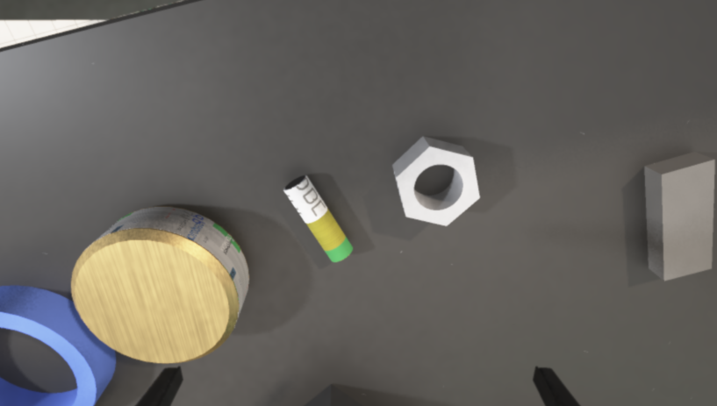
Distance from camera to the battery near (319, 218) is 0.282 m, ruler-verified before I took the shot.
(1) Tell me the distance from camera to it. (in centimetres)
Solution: 28.2 centimetres
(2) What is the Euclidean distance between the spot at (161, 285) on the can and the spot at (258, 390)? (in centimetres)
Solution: 15 centimetres
